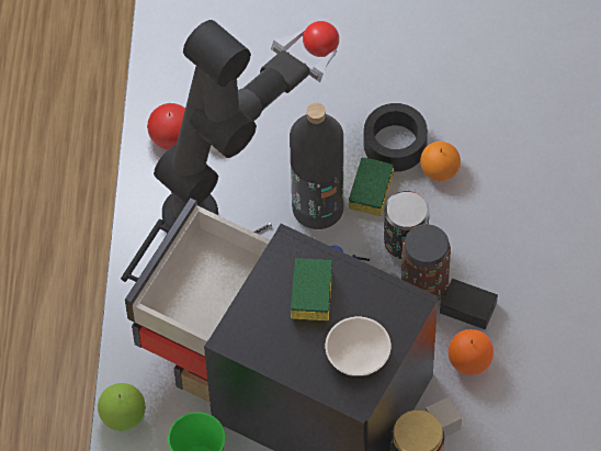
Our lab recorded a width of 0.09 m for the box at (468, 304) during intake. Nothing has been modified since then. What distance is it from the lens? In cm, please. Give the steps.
True span = 9.0 cm (your figure)
Opposite edges: (445, 295), (492, 312)
Span in the image = √((492 − 445)² + (312 − 295)²) = 50 px
Focal length ≈ 2680 px
Depth = focal length × true span / span in the image = 2680 × 9.0 / 50 = 482.4 cm
